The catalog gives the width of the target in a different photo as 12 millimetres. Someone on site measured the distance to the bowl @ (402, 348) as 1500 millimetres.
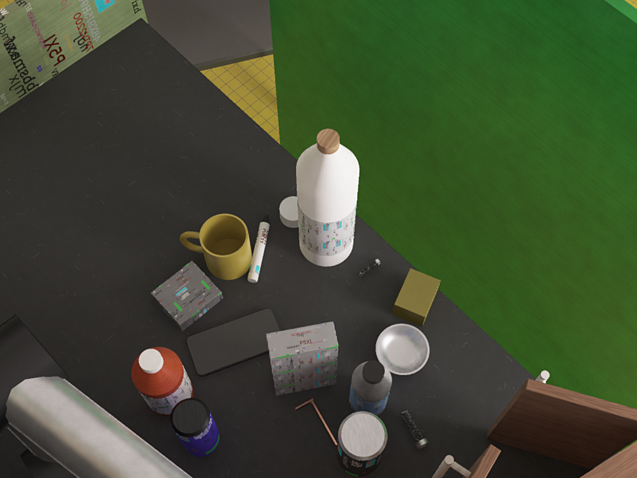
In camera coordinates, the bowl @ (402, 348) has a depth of 1500 millimetres.
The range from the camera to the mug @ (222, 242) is 1592 millimetres.
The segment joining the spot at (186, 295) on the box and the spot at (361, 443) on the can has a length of 432 millimetres.
